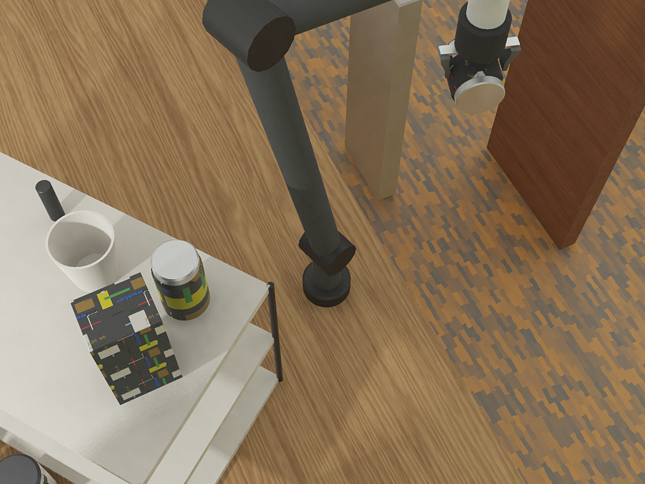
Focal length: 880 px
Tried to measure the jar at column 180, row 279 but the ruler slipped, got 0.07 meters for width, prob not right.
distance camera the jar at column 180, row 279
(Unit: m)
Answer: ~1.03 meters.
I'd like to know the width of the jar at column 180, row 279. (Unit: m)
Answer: ~0.06 meters.
